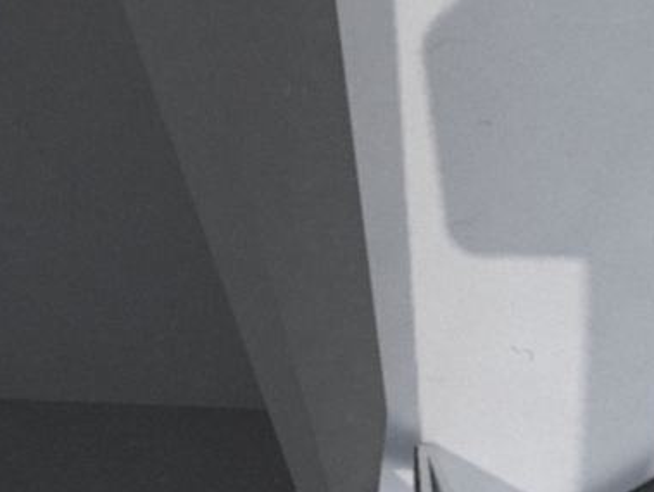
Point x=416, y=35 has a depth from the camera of 0.07 m.
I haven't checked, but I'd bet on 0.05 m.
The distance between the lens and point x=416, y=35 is 0.07 m.
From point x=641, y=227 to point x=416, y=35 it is 0.04 m.
